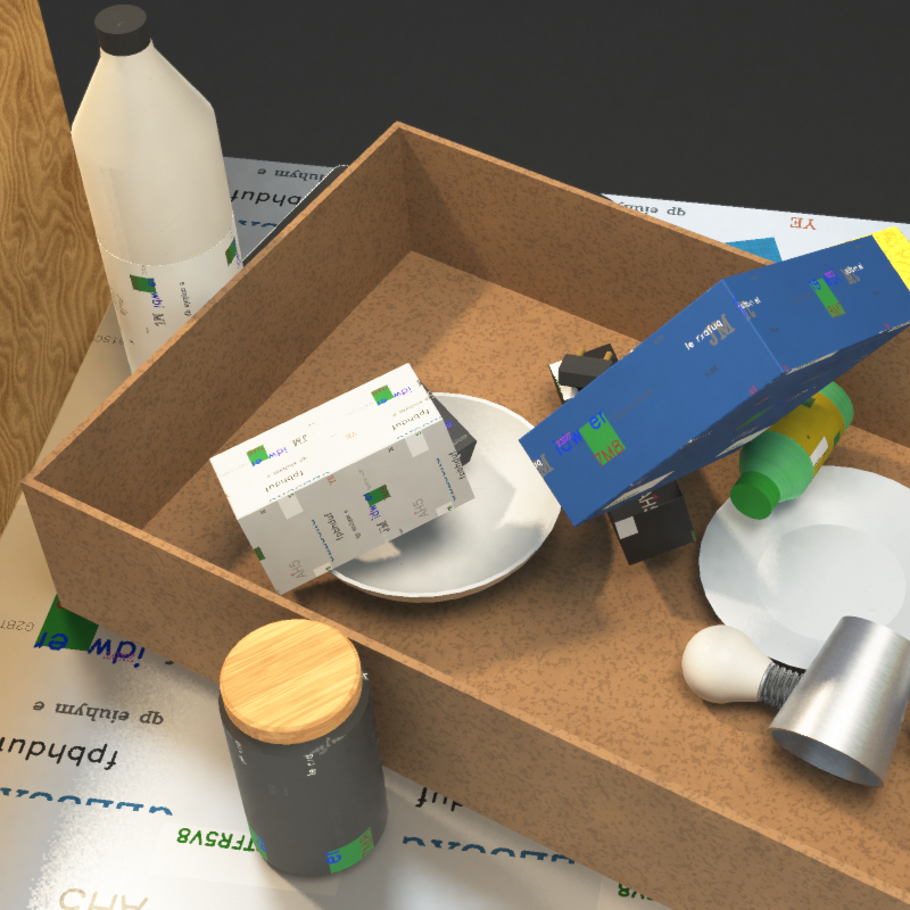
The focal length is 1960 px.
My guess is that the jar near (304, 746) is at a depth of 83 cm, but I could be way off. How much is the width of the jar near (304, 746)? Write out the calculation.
Depth ≈ 106.2 cm
Opposite edges: (234, 765), (375, 729)
Apparent size = √((375 - 234)² + (765 - 729)²) = 146 px
Actual size = depth · apparent size / focal length = 106.2 · 146 / 1960 = 7.9 cm
